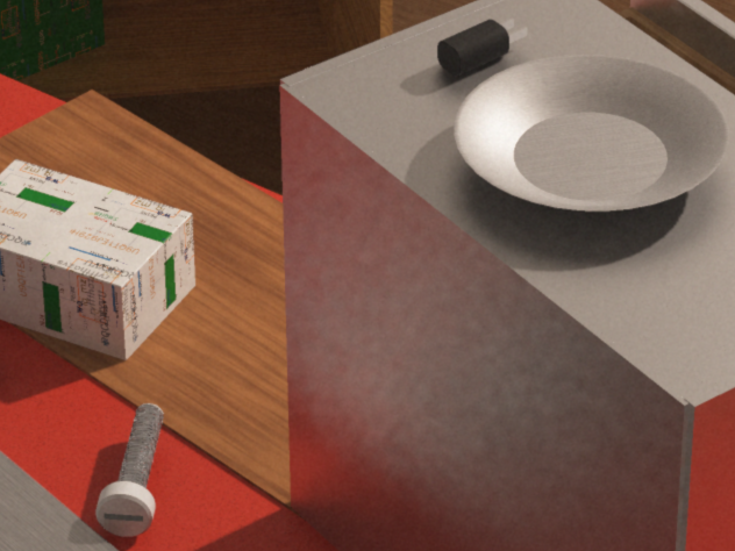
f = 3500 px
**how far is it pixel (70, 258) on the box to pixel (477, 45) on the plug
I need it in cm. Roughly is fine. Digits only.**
44

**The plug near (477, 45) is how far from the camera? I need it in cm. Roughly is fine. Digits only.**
216

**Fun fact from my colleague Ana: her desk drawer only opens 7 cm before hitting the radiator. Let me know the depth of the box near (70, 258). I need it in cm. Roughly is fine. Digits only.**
247

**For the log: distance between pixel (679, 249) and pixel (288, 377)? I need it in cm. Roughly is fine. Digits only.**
37

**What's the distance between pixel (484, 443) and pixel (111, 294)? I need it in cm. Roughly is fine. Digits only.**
44

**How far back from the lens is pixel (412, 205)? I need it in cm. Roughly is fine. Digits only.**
207

